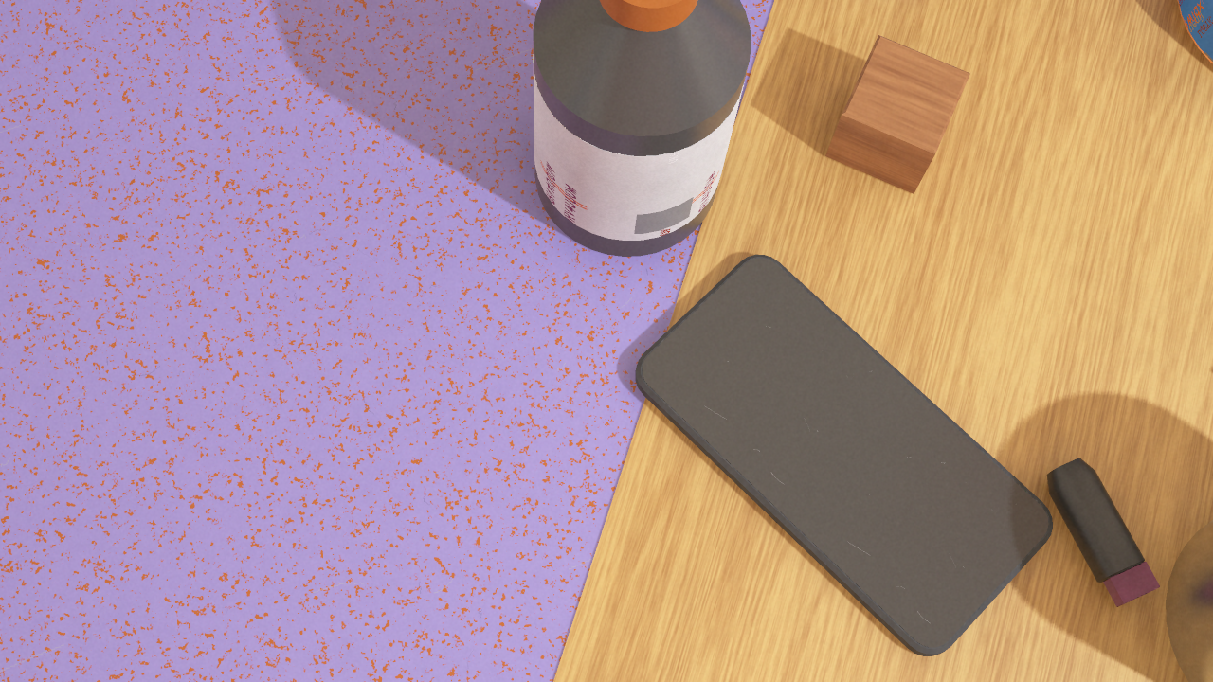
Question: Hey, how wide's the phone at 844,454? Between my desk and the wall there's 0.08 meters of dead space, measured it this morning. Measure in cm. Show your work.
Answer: Depth ≈ 52.8 cm
Opposite edges: (776, 522), (907, 379)
Apparent size = sqrt((907 - 776)^2 + (522 - 379)^2) = 194 px
Focal length ≈ 1550 px
Real size = depth * apparent size / focal length = 52.8 * 194 / 1550 = 6.6 cm
